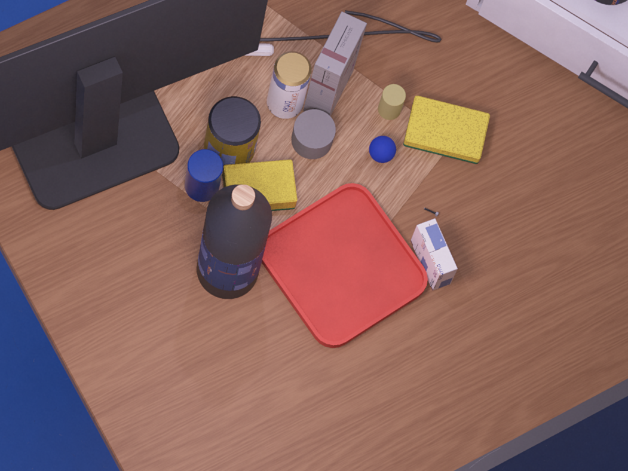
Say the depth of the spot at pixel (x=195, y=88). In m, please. 3.92 m.
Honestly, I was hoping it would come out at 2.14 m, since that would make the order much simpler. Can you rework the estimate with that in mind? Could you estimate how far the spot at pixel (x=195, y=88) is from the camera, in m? 3.92 m.
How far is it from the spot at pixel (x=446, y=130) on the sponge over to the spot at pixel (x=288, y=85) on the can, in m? 0.26 m.
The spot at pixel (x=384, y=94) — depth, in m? 3.88 m.
